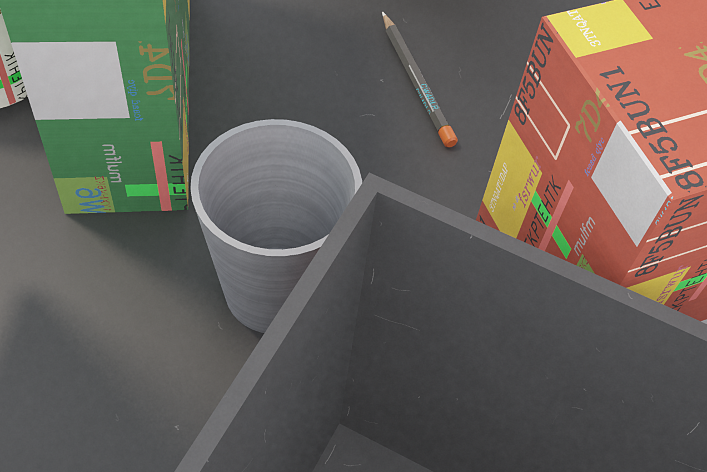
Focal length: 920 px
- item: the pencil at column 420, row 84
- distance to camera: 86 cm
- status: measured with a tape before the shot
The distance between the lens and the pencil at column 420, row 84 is 86 cm.
